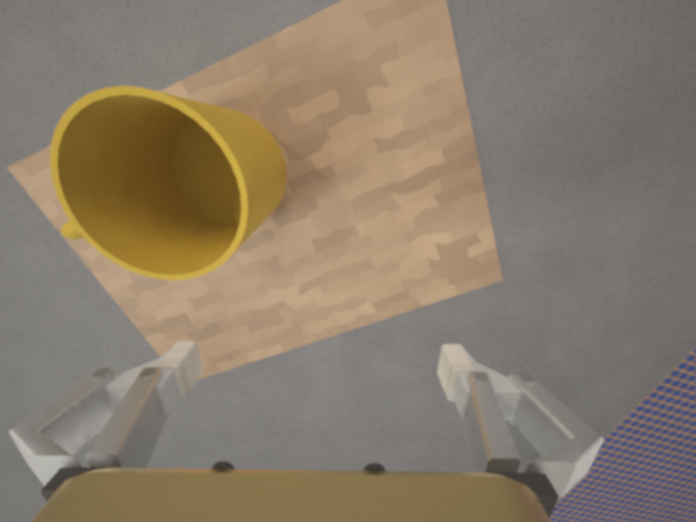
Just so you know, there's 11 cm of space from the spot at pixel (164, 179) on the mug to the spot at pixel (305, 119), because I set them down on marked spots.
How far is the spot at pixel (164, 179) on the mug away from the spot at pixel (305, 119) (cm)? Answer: 11 cm
